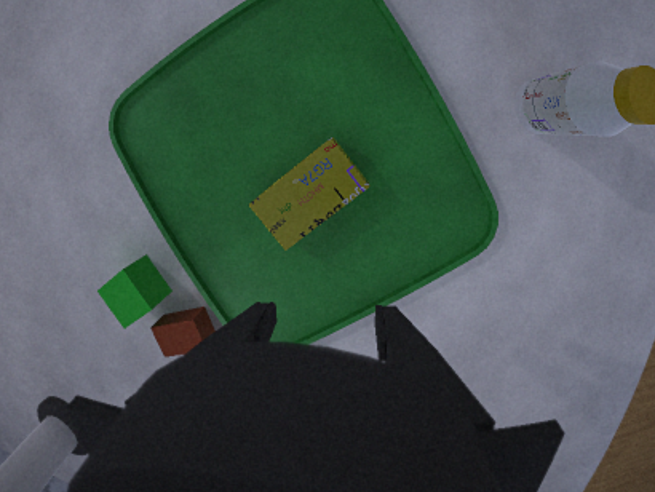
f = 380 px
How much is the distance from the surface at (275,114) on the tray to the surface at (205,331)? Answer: The distance is about 185 millimetres.
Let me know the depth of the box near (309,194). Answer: The camera is 254 millimetres from the box near (309,194).
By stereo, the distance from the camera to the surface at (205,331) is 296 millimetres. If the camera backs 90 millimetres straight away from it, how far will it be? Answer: Going by the figure you gave, it's 386 millimetres.
